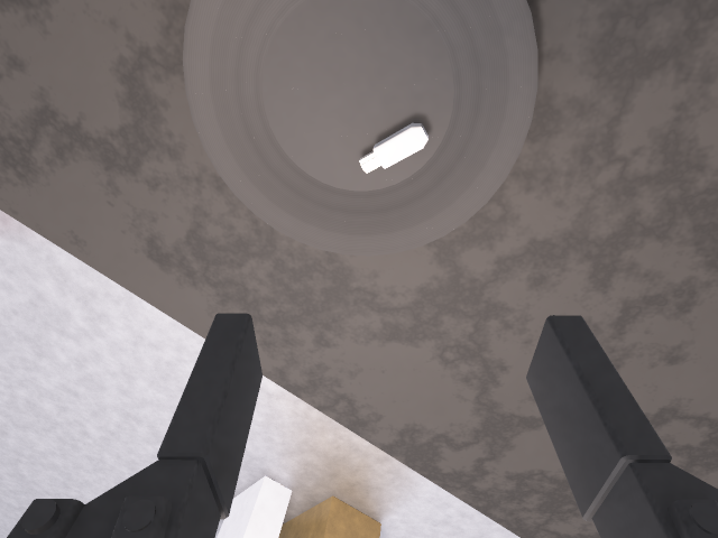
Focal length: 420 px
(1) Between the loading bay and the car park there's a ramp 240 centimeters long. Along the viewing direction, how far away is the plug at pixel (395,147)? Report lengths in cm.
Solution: 31.8 centimeters
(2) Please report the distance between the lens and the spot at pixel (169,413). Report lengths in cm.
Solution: 174.2 centimeters
